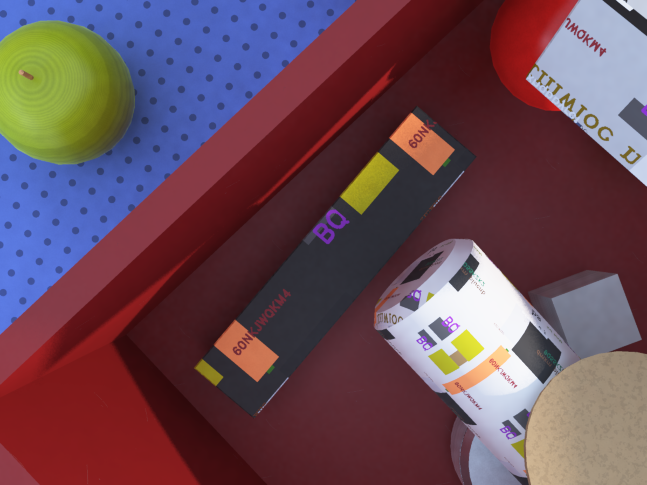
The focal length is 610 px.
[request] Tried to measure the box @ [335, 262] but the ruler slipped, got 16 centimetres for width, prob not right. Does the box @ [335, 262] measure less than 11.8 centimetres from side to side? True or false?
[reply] True.
